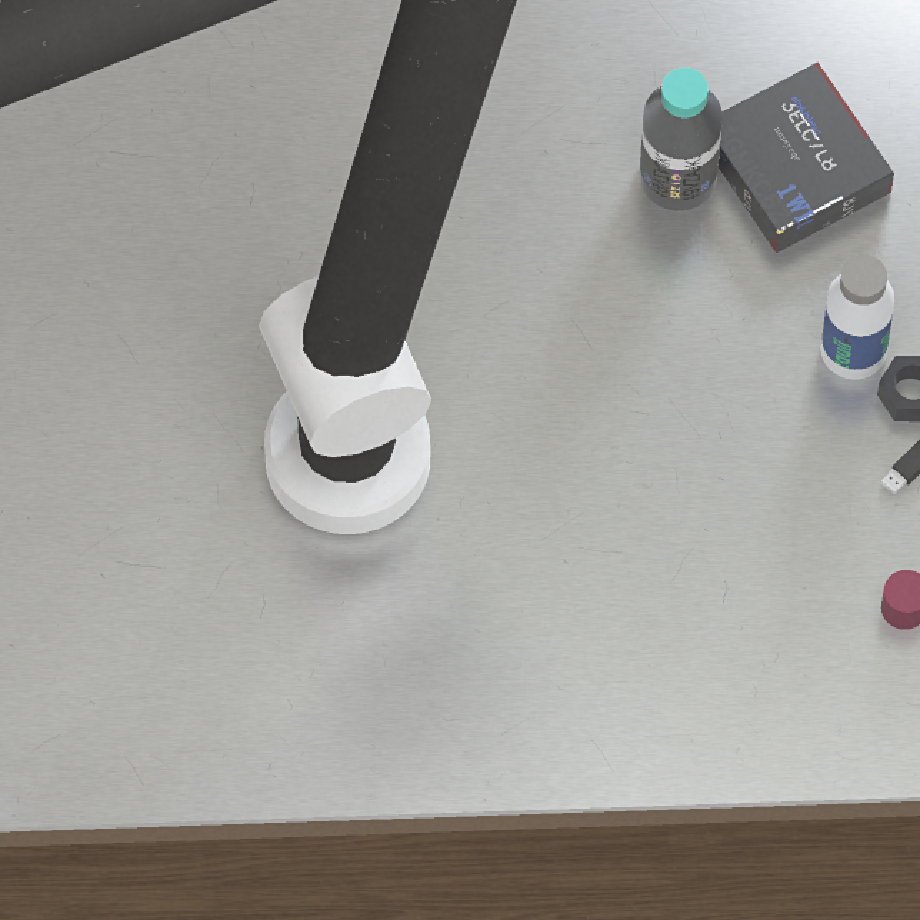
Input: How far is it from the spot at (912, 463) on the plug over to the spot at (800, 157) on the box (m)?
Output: Approximately 0.23 meters
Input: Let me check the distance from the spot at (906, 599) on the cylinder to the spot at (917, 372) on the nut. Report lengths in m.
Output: Approximately 0.17 meters
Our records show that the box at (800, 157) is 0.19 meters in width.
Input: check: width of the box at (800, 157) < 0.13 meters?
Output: No
